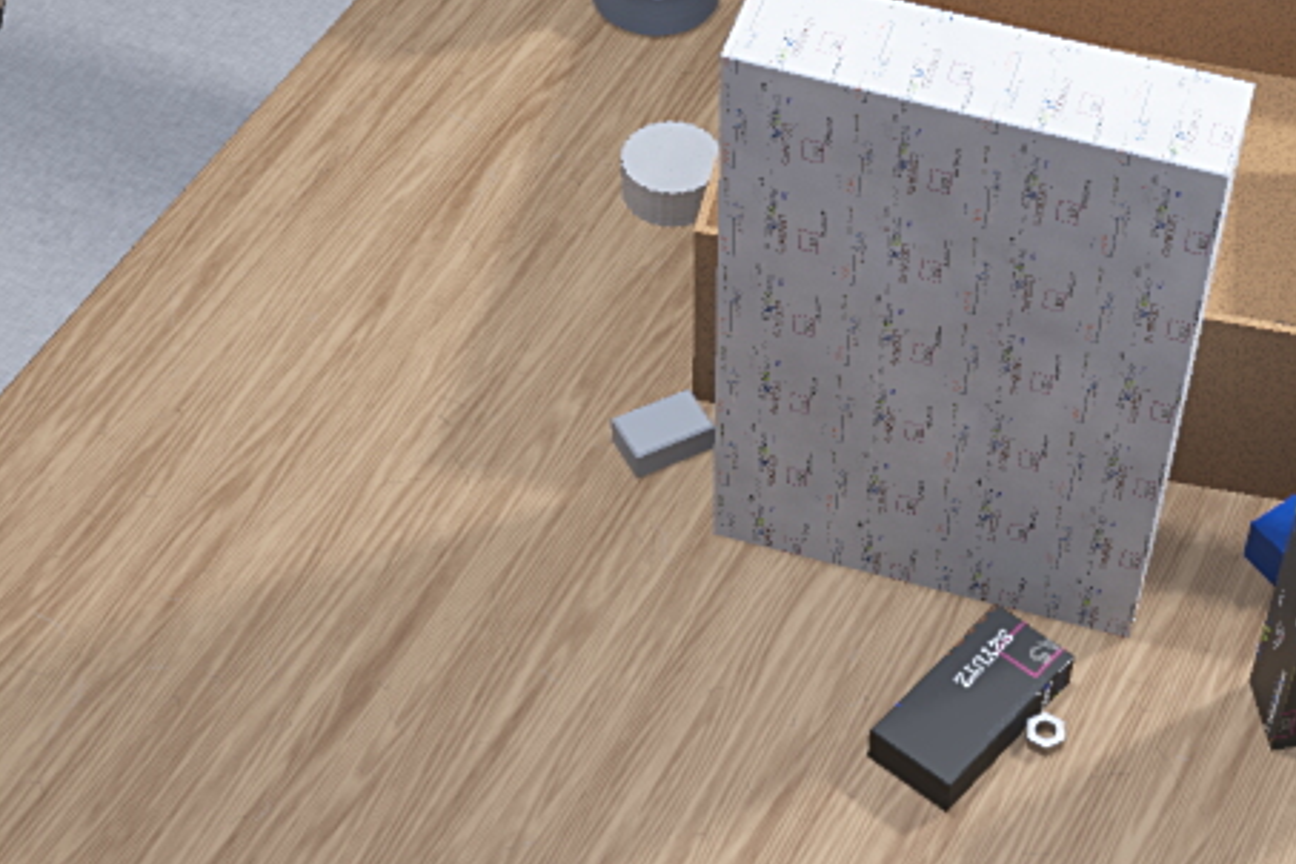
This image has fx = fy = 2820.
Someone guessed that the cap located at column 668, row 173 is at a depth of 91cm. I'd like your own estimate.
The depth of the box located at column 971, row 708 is 126cm.
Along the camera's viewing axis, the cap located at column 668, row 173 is 144cm out.
